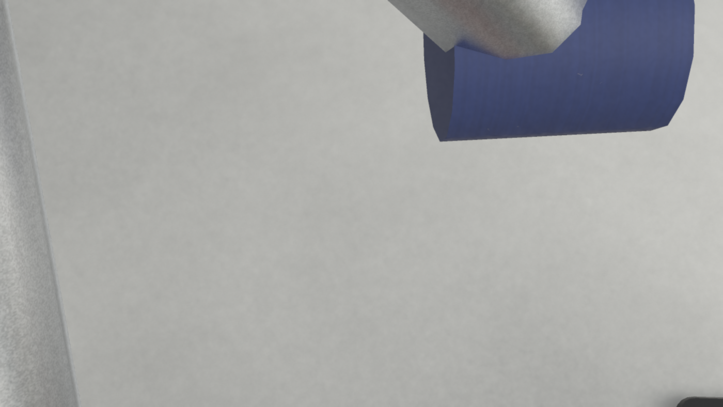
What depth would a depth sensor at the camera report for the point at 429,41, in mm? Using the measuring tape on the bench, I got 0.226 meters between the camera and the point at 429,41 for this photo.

226

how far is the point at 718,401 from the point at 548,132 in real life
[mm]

179

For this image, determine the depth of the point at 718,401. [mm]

339

